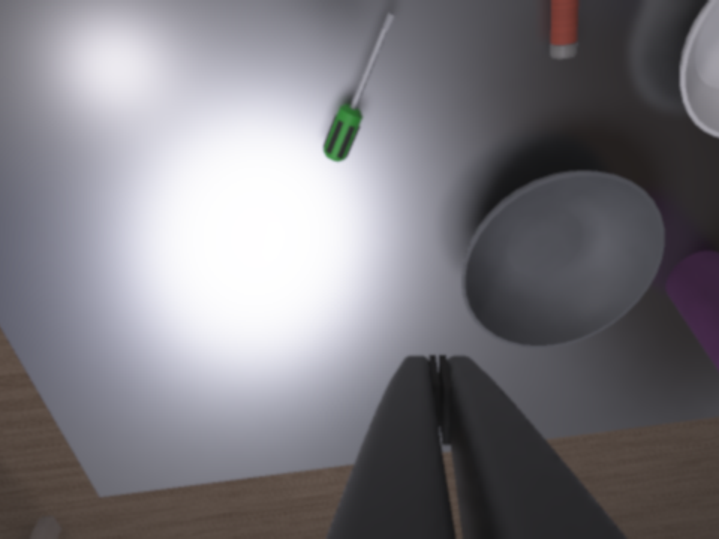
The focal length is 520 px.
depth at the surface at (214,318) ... 47.6 centimeters.
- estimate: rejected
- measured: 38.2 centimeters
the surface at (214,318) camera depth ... 38.2 centimeters.
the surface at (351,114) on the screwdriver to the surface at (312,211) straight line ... 7.3 centimeters.
